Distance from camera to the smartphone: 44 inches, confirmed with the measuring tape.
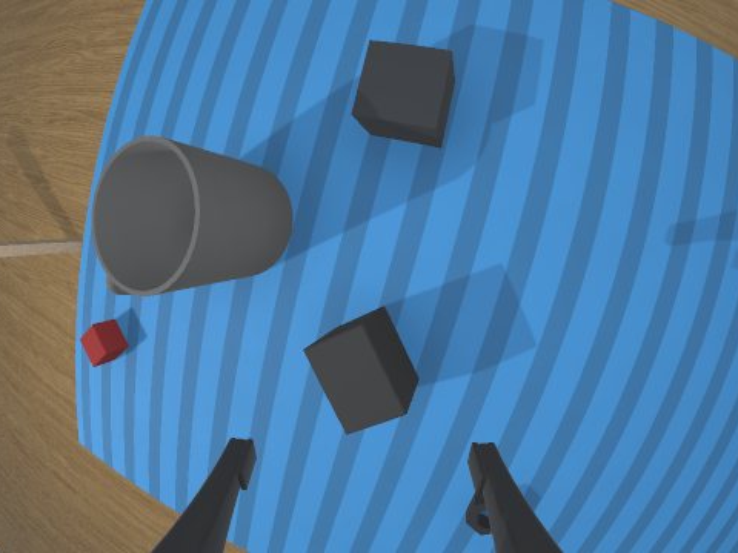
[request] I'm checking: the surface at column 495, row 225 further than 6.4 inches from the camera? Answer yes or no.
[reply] yes
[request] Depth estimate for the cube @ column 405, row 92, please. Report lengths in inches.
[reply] 8.3 inches
